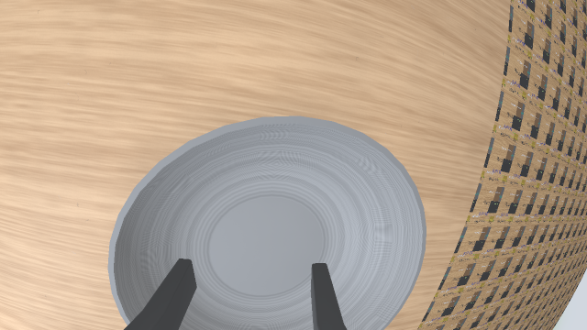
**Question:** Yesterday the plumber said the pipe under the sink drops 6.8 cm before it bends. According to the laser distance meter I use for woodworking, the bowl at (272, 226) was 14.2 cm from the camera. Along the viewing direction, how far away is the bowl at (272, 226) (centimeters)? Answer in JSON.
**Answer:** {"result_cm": 14.2}

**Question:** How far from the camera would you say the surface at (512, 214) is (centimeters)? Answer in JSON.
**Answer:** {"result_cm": 102.6}

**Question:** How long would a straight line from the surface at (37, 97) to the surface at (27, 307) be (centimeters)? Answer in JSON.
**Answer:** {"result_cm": 13.4}

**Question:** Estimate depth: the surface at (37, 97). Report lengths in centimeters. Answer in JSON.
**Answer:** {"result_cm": 9.8}

